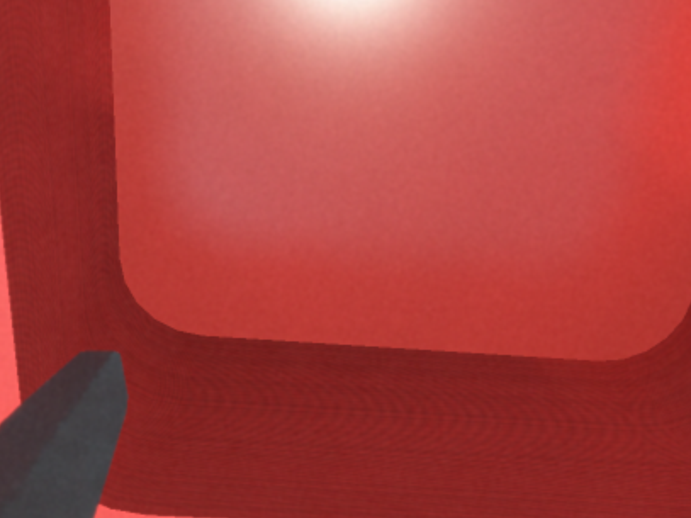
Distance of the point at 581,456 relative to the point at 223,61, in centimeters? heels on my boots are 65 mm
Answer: 12.5 centimeters
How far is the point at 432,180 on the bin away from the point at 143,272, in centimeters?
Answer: 8 centimeters
